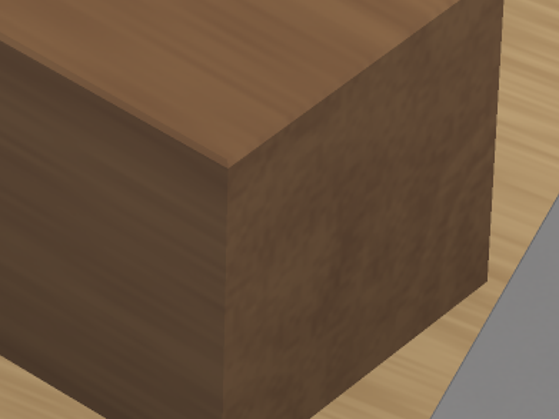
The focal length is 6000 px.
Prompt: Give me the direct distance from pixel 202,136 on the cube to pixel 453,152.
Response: 2 inches

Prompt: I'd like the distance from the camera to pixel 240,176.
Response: 29.2 inches

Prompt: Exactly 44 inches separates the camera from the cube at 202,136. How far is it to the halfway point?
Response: 22 inches

